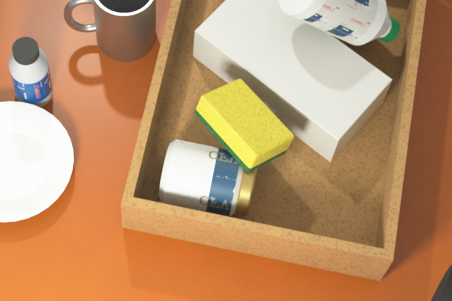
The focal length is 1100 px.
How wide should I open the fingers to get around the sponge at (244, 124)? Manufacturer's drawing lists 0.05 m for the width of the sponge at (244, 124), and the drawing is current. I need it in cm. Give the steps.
True span = 5.0 cm (your figure)
So the width is 5.0 cm.
